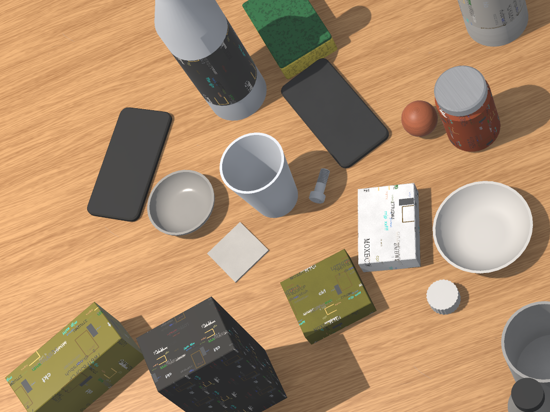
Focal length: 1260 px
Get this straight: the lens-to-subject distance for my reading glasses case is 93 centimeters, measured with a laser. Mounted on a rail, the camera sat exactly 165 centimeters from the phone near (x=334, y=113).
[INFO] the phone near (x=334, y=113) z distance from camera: 165 centimeters
